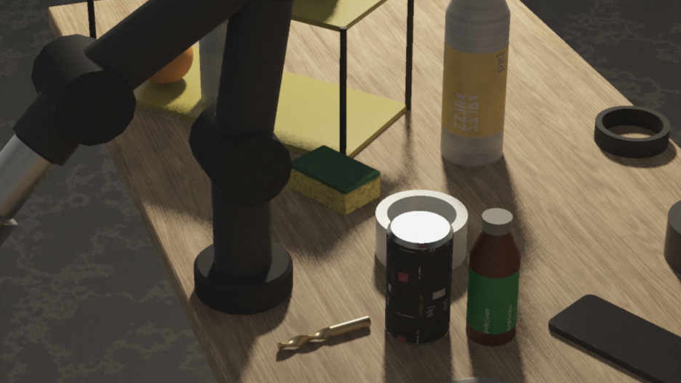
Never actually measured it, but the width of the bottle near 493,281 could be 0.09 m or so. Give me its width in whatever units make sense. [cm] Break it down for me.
Distance: about 160.6 cm
Edge pixels: (468, 275), (519, 278)
Apparent size = sqrt((519 - 468)^2 + (278 - 275)^2) = 51 px
Focal length: about 1630 px
Real size = distance * apparent size / focal length = 160.6 * 51 / 1630 = 5.0 cm
